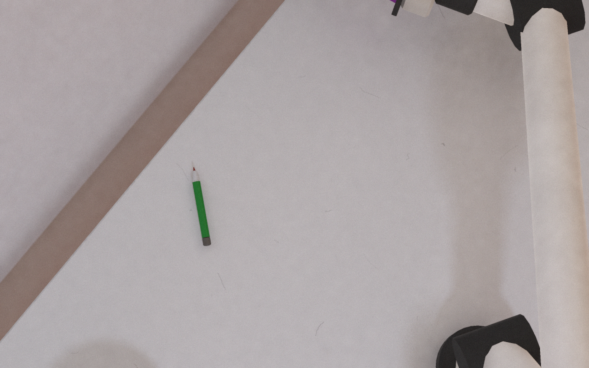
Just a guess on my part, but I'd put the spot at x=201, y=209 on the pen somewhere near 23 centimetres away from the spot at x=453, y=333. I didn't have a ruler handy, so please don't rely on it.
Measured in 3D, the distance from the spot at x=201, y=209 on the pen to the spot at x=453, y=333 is 30 centimetres.
